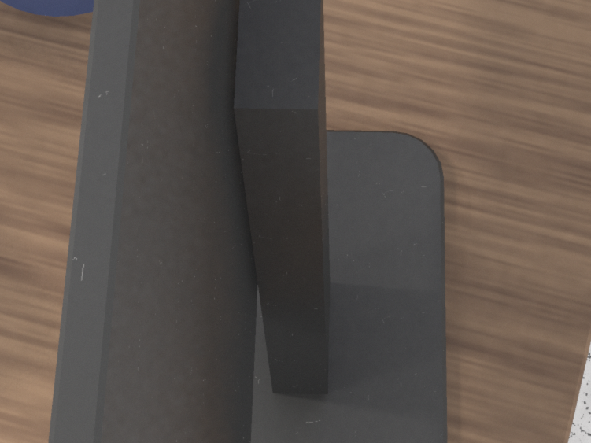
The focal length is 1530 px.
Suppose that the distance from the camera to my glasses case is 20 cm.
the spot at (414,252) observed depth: 73 cm
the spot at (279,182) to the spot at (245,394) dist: 9 cm
